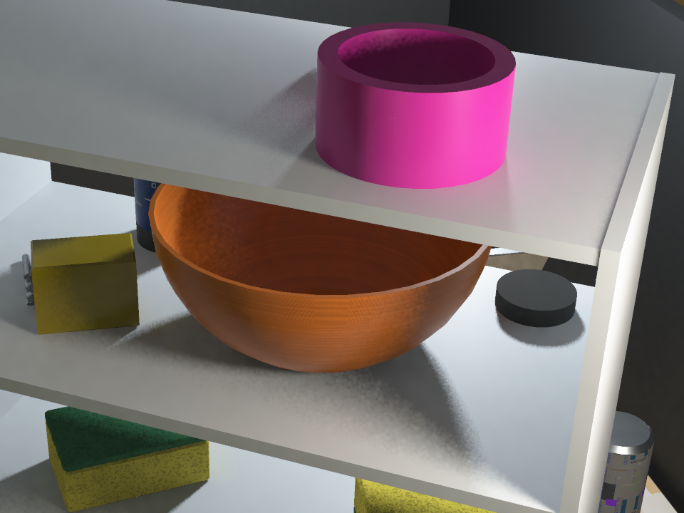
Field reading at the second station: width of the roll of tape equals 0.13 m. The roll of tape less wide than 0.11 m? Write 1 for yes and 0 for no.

0

